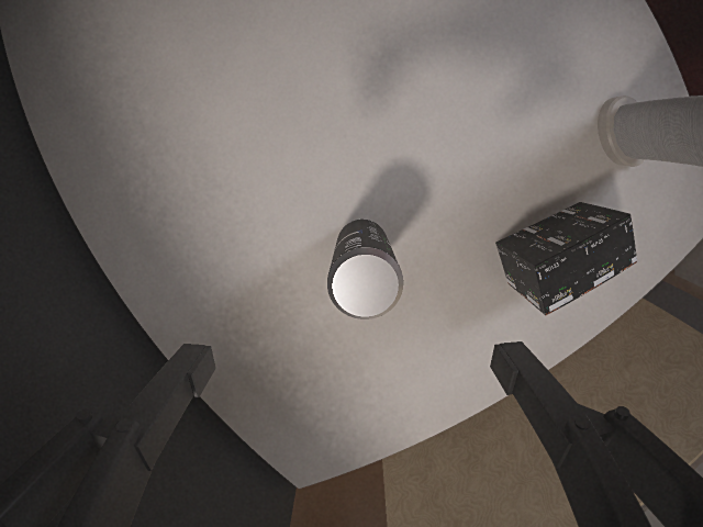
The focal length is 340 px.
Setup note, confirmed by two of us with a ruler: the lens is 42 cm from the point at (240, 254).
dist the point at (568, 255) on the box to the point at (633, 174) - 25 cm
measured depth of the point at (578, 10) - 31 cm
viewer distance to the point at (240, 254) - 42 cm
